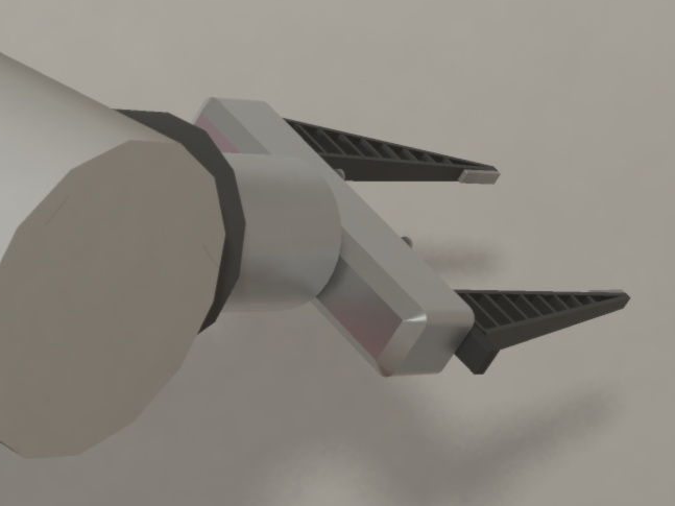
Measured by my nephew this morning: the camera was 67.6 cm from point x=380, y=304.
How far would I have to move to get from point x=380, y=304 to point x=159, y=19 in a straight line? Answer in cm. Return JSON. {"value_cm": 27.5}
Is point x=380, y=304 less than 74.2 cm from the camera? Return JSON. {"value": true}
